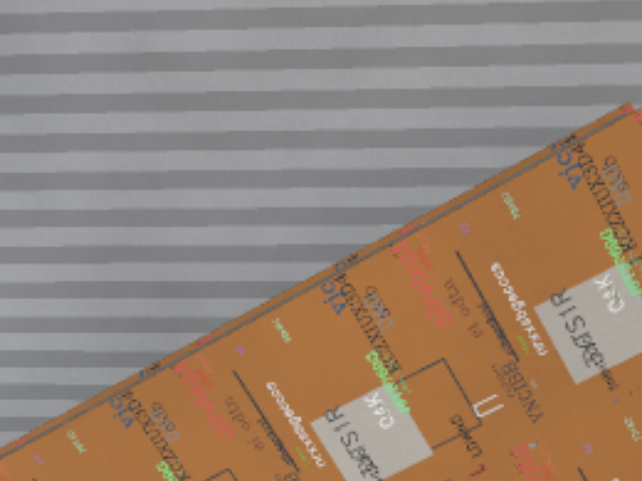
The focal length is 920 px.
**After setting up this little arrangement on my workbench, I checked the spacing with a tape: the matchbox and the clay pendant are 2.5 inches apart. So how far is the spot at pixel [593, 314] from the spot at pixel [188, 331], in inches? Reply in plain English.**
Straight line: 3.9 inches.

